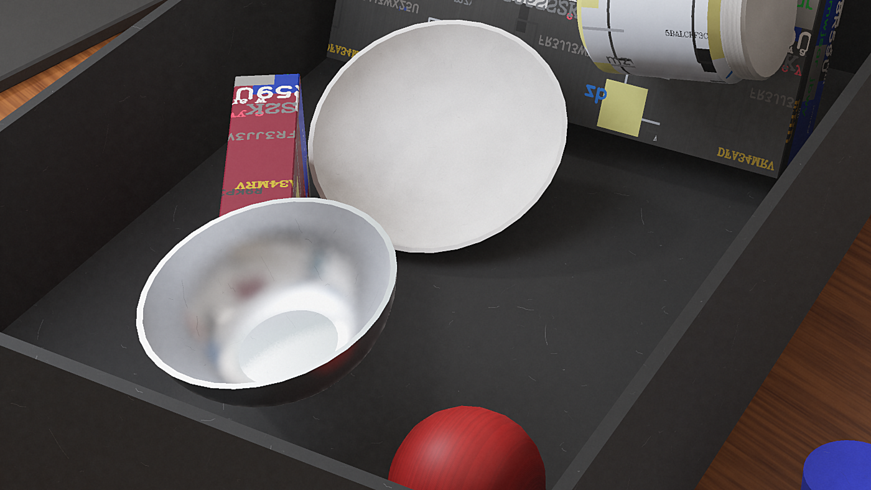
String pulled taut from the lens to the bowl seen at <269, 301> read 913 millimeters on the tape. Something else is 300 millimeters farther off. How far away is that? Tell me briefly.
That would be 1213 millimeters.
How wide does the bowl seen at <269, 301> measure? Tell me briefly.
126 millimeters wide.
